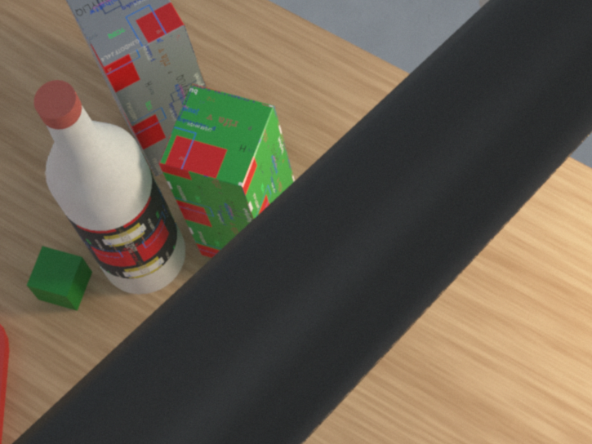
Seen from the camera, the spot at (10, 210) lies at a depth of 132.4 cm.
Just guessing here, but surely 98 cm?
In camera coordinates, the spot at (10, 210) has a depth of 132.4 cm.
